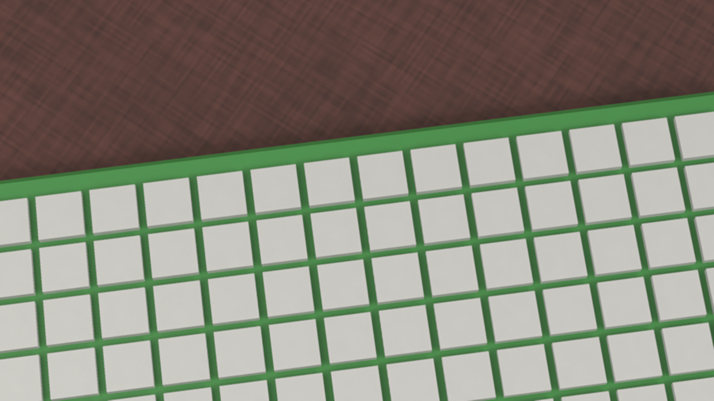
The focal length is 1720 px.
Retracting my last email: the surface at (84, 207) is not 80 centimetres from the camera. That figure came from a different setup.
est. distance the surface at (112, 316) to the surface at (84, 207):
4 centimetres.
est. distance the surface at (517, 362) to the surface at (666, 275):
6 centimetres.
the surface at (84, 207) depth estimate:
61 centimetres.
